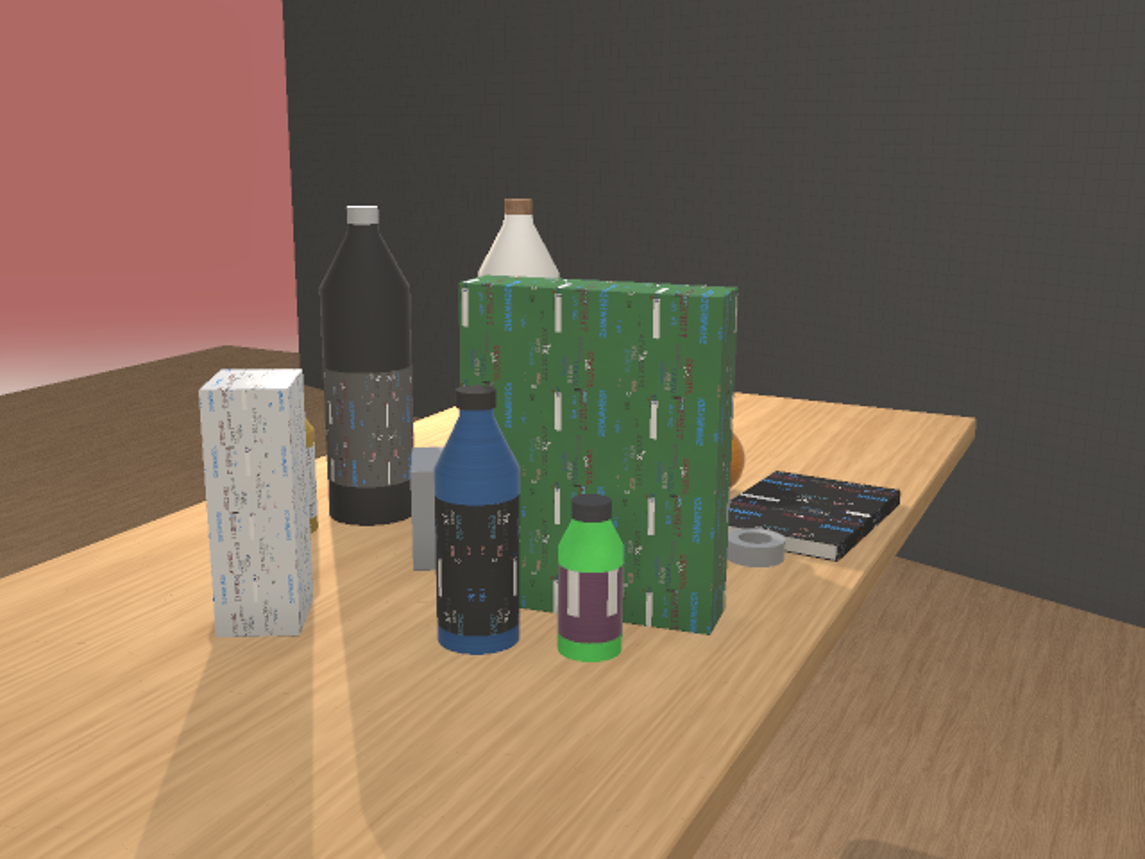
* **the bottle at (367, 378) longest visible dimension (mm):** 312
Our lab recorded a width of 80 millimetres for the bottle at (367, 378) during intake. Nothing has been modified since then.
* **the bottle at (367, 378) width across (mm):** 80
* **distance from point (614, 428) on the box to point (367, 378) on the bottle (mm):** 310
